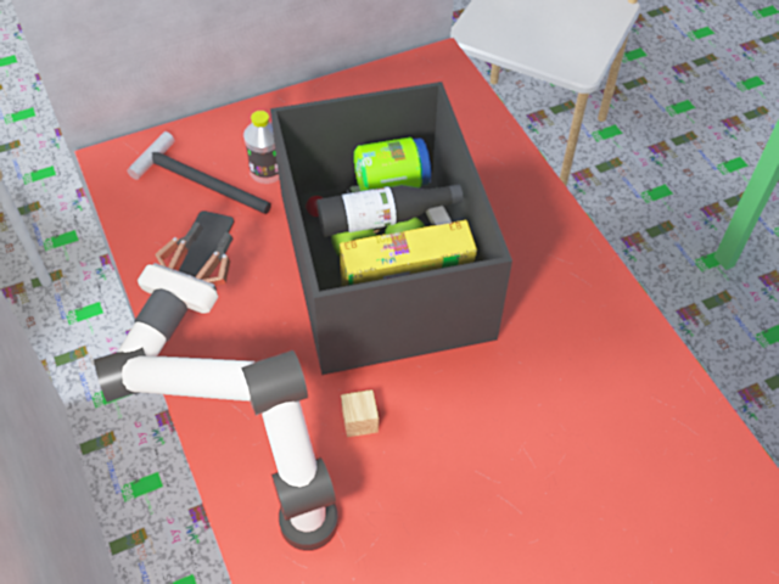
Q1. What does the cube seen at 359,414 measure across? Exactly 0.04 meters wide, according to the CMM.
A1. 0.04 meters

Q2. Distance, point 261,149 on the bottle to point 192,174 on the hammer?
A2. ~0.12 meters

